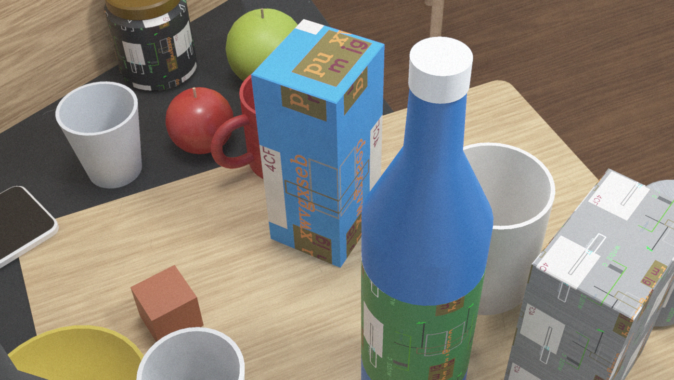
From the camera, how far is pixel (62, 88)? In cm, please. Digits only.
84.9

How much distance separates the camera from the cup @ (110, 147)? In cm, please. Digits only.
72.1

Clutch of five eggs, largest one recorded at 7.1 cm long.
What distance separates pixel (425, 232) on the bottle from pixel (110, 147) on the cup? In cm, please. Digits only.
36.5

